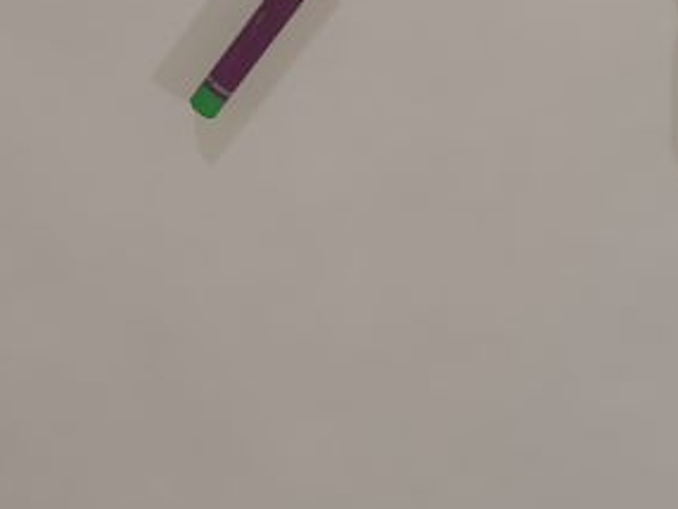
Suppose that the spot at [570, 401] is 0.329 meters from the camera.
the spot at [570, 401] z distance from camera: 0.329 meters.
